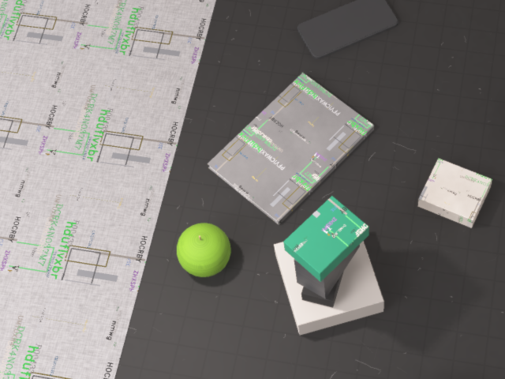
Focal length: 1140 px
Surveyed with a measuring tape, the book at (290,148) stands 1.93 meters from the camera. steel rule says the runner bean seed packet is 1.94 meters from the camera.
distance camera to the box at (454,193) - 1.85 meters
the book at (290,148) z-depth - 1.93 meters
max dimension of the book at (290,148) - 0.24 meters
